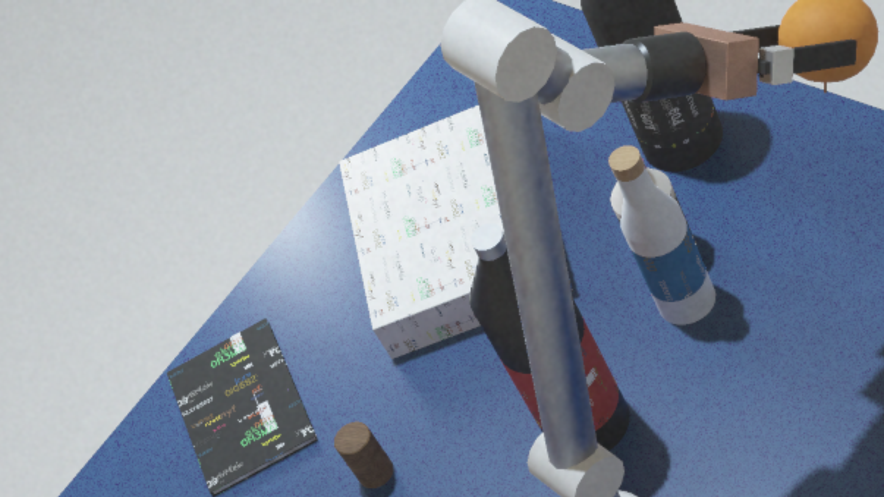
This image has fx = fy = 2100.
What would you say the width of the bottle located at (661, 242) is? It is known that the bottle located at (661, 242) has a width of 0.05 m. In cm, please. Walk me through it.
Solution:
Real span ≈ 5.0 cm (given)
Answer: 5.0 cm
